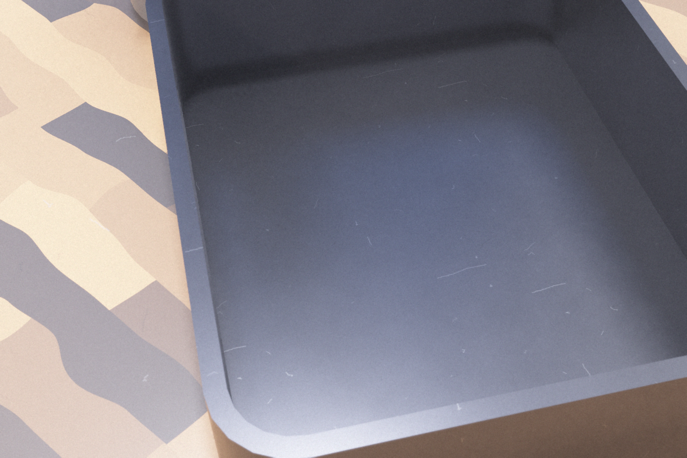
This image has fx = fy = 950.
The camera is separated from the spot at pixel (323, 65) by 53 centimeters.
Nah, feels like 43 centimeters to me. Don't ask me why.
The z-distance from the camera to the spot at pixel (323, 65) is 53 centimeters.
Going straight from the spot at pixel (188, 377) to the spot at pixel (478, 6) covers 27 centimeters.
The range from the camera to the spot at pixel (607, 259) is 43 centimeters.
